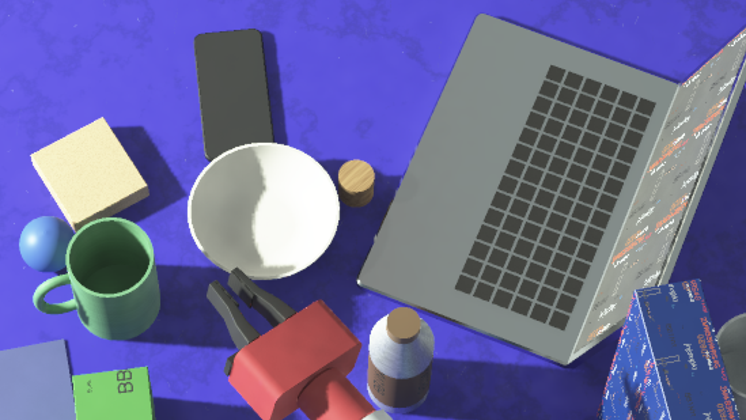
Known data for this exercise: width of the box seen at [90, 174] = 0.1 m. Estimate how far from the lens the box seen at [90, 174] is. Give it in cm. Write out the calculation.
True span = 10.0 cm (your figure)
Edge pixels: (53, 197), (125, 153)
Span in the image = sqrt((125 - 53)**2 + (197 - 153)**2) = 84 px
Focal length ~ 2320 px
Depth = focal length * true span / span in the image = 2320 * 10.0 / 84 = 276.2 cm
